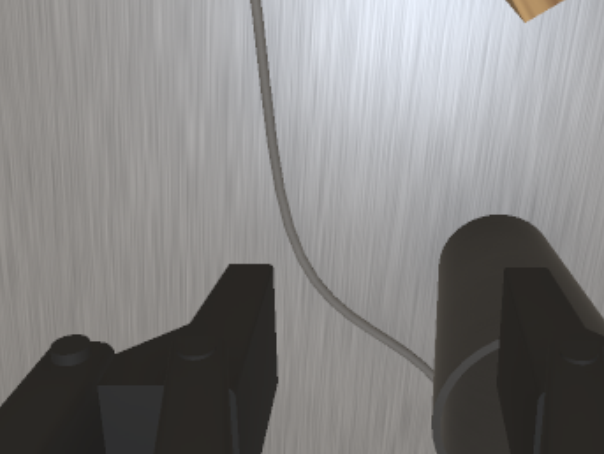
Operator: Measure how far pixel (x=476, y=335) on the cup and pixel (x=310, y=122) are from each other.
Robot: 0.119 meters
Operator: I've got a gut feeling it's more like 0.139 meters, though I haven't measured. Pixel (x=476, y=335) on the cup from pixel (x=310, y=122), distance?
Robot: 0.119 meters
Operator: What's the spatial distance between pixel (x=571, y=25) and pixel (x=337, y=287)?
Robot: 0.153 meters
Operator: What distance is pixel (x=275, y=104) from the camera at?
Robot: 0.328 meters
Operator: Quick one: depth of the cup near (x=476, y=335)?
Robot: 0.259 meters
